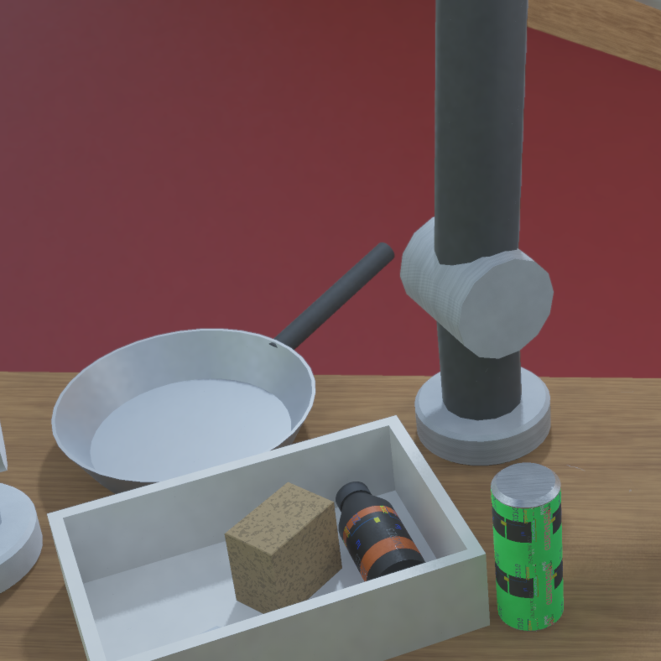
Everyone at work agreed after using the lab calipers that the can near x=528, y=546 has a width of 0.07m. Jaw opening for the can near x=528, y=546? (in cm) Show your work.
Real size ~ 7.0 cm (your figure)
So the width is 7.0 cm.
